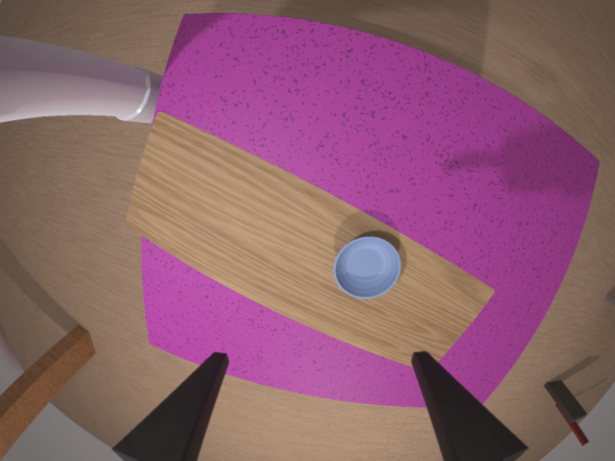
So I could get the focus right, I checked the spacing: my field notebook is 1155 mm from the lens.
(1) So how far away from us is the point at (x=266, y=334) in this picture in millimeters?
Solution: 419 mm.
